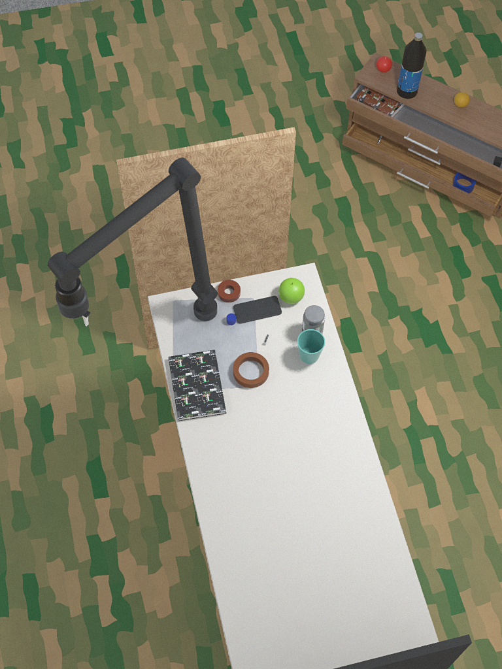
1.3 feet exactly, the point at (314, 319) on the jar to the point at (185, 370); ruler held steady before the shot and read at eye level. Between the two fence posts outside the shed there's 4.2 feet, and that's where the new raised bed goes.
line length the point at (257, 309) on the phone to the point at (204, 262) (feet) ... 1.1
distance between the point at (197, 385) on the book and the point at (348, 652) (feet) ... 2.8
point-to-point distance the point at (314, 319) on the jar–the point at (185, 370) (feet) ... 1.3
